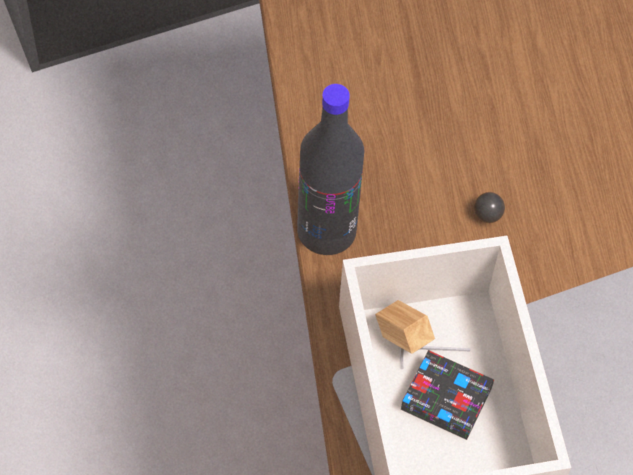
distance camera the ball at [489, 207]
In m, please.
Maybe 2.09 metres.
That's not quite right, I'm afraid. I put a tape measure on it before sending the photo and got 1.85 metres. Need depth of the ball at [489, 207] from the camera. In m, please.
1.85 metres, as you mentioned.
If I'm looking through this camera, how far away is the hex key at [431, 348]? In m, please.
The depth is 1.79 metres.
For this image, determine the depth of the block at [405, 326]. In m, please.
The depth is 1.74 metres.
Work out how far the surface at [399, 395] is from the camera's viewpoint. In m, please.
The depth is 1.77 metres.
